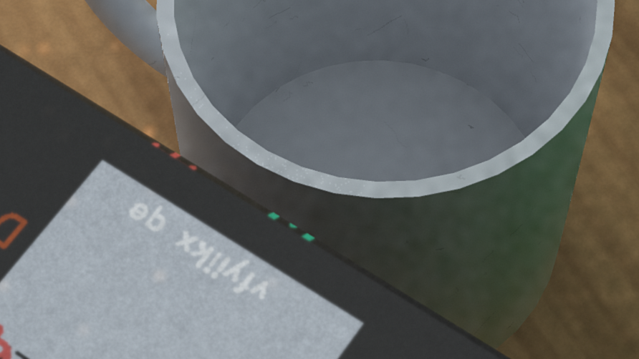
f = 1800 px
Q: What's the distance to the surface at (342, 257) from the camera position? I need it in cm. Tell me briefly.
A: 15.7 centimeters, roughly.
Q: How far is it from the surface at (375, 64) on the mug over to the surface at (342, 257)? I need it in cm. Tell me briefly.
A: Roughly 24.7 centimeters in a straight line.
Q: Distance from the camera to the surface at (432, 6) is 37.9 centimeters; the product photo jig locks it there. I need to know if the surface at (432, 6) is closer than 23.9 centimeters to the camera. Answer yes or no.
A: No
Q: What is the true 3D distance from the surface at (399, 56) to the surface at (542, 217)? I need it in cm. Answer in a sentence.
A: I get 8.2 centimeters.
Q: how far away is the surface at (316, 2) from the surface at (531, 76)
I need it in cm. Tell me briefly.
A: Straight line: 4.8 centimeters.
